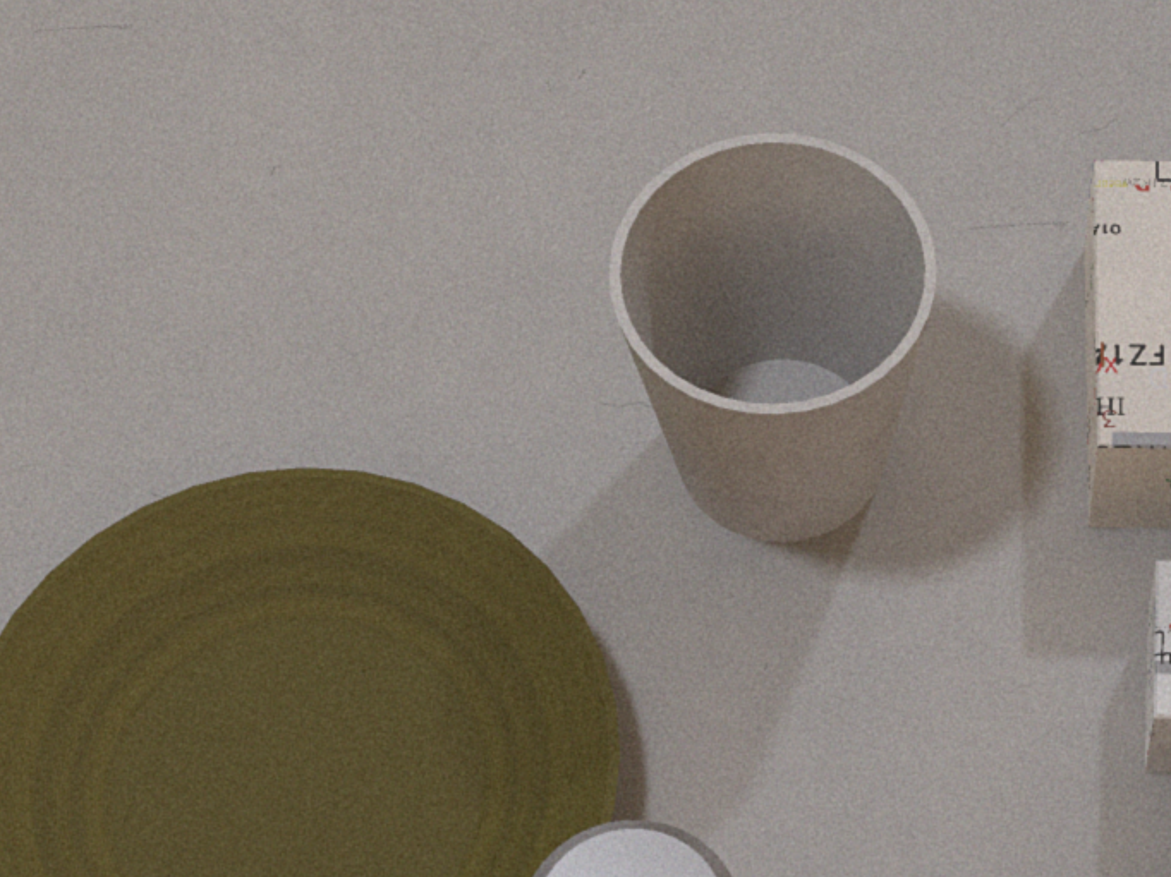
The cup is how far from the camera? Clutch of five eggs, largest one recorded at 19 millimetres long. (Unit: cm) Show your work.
Actual size ≈ 8.4 cm
Opposite edges: (646, 387), (934, 271)
Apparent size = sqrt((934 - 646)^2 + (387 - 271)^2) = 310 px
Focal length ≈ 3690 px
Depth = focal length * actual size / apparent size = 3690 * 8.4 / 310 = 100.0 cm
